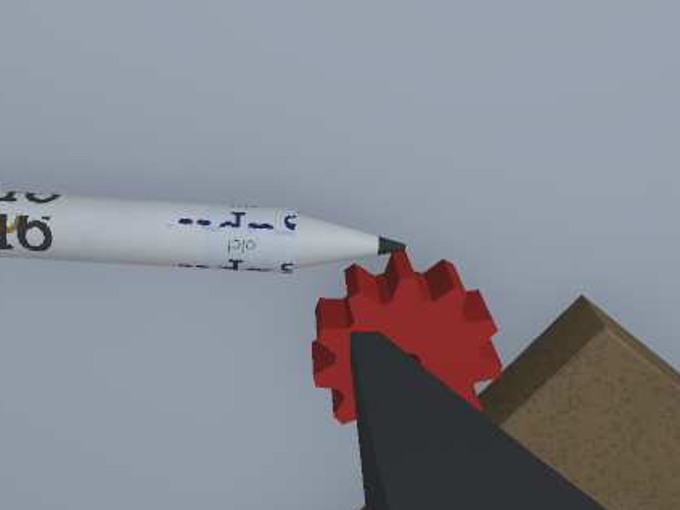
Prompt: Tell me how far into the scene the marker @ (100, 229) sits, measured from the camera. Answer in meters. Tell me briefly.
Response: Estimated at 0.203 m.

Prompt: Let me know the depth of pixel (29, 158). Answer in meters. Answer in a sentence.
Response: I'd say 0.211 m.

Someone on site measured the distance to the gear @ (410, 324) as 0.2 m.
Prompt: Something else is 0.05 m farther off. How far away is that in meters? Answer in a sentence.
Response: It works out to 0.25 m.

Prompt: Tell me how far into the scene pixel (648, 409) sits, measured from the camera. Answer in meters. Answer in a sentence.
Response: The depth is 0.211 m.

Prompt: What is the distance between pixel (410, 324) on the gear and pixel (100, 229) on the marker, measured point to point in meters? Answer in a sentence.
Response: It comes to 0.076 m.

